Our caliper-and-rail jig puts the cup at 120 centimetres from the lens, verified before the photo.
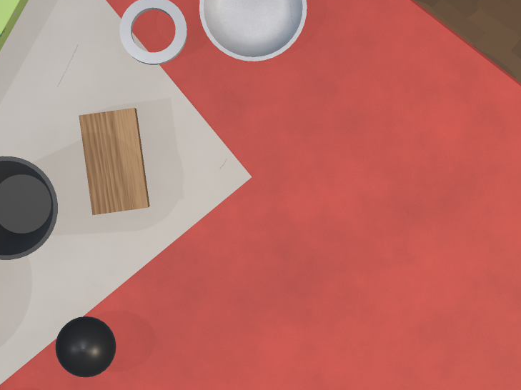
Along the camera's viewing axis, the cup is 120 centimetres out.
